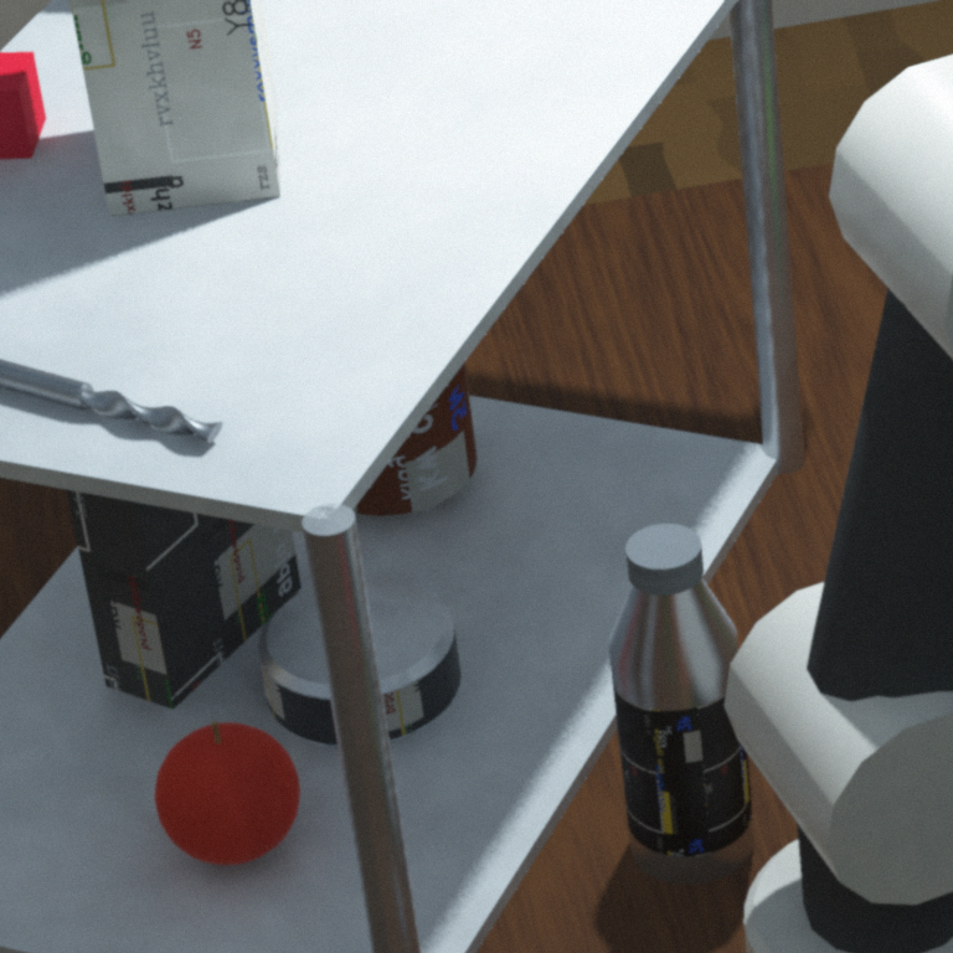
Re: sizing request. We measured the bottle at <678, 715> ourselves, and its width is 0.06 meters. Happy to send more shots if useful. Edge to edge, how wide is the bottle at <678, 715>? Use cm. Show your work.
Physical size ≈ 6.0 cm (your figure)
So the width is 6.0 cm.
